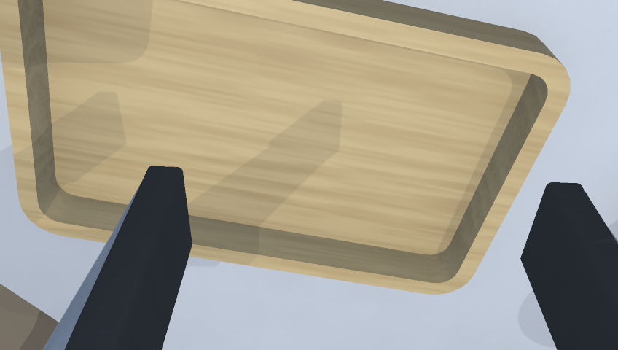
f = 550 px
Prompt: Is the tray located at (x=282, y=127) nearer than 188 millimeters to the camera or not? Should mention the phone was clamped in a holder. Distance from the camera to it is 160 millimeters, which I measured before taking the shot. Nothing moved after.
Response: yes

